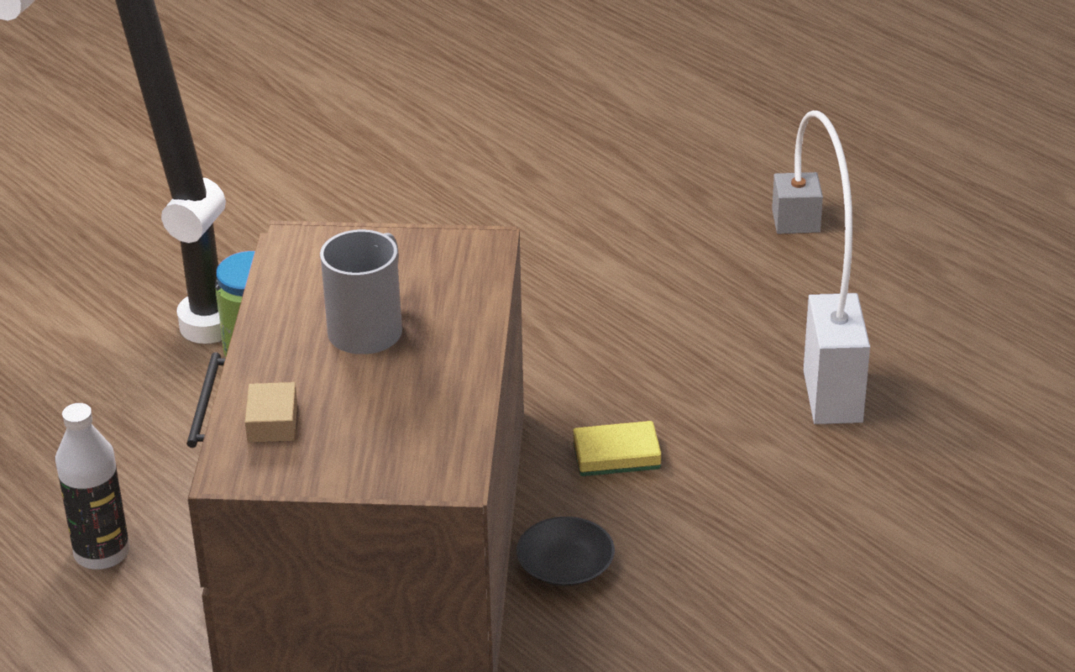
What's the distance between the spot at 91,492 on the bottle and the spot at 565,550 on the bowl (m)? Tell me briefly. It's about 0.53m.
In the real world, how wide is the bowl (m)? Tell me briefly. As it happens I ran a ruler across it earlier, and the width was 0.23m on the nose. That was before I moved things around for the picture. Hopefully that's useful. 0.23m
